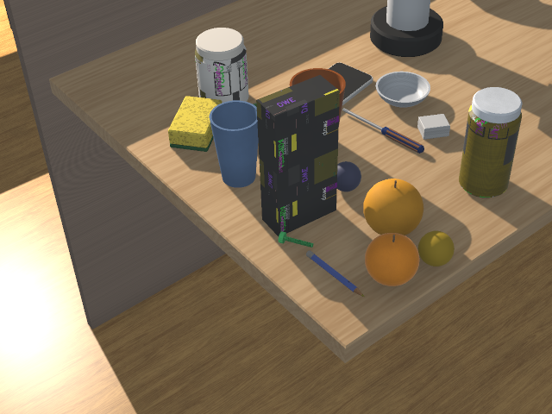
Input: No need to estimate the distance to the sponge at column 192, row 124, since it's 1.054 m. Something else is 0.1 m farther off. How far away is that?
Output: 1.154 m.
